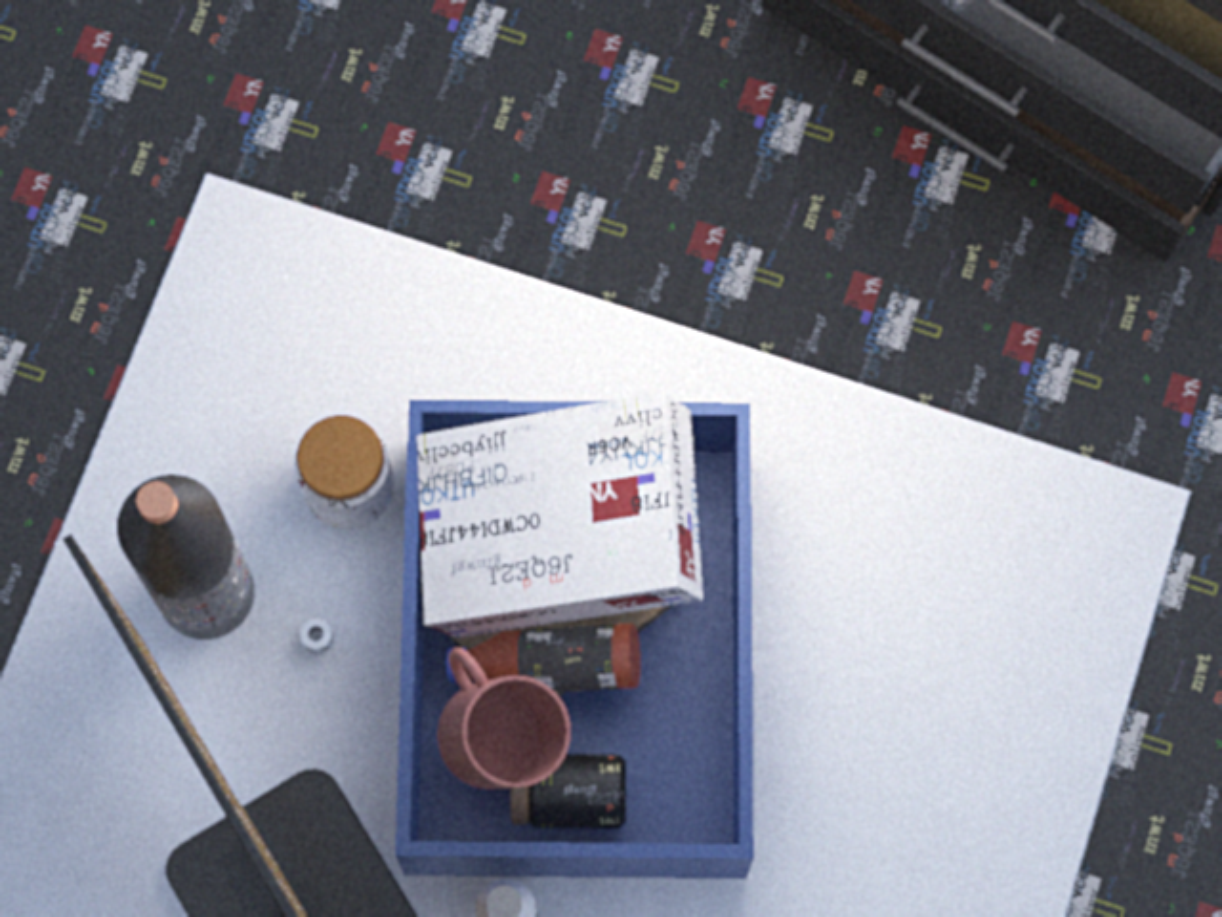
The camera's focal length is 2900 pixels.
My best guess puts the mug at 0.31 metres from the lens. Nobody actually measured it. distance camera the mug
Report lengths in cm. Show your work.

Physical span ≈ 10.7 cm
Endpoints: (445, 709), (562, 756)
Apparent span = √((562 − 445)² + (756 − 709)²) = 126 px
Depth = focal length × physical span ÷ apparent span = 2900 × 10.7 ÷ 126 = 246.3 cm
